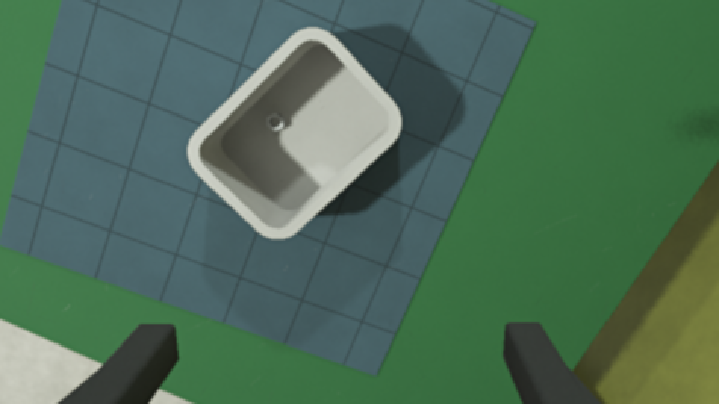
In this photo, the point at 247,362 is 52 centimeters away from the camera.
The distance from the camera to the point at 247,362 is 52 centimeters.
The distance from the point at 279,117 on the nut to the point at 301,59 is 5.4 centimeters.
